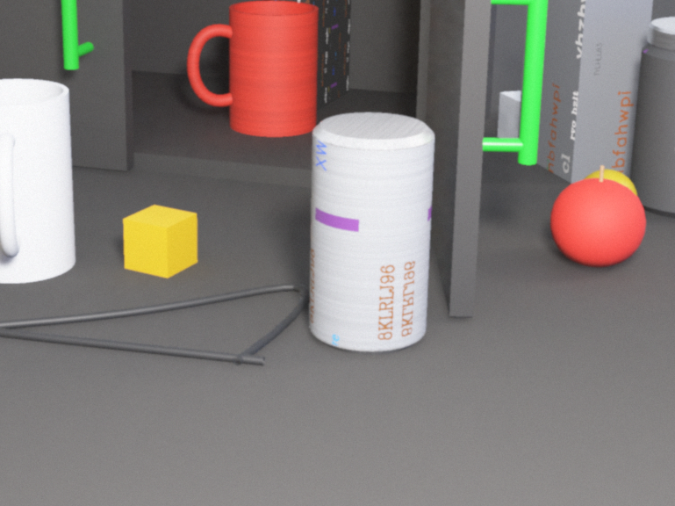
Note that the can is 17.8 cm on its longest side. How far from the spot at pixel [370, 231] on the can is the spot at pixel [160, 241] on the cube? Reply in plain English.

I get 24.1 cm.

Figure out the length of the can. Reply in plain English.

17.8 cm end to end.

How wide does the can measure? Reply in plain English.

8.7 cm

